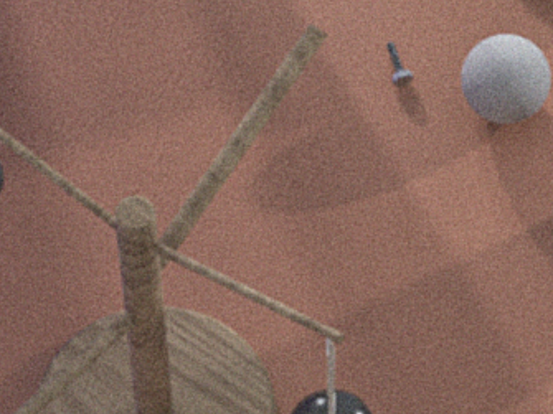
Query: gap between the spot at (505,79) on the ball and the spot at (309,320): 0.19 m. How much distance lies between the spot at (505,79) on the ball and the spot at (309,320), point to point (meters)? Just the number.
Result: 0.19
